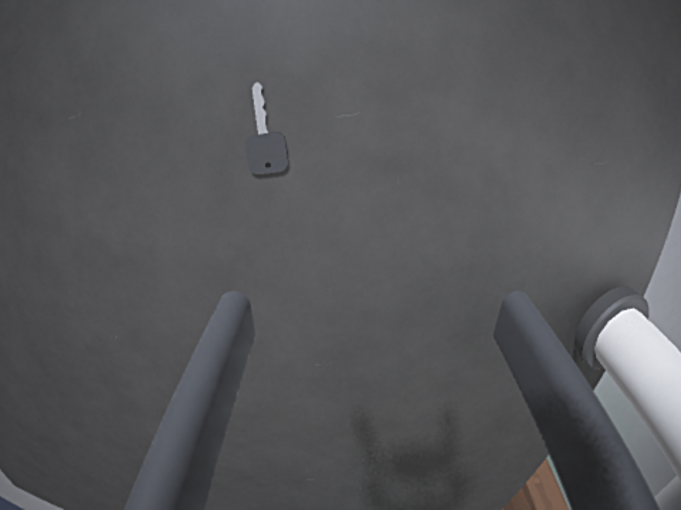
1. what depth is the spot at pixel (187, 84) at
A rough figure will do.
0.2 meters
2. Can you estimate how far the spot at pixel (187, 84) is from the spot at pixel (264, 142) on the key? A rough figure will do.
0.07 meters
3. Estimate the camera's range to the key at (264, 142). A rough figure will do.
0.22 meters
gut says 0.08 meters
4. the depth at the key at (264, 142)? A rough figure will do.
0.22 meters
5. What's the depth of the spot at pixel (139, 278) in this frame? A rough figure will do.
0.26 meters
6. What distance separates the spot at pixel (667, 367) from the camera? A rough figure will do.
0.19 meters
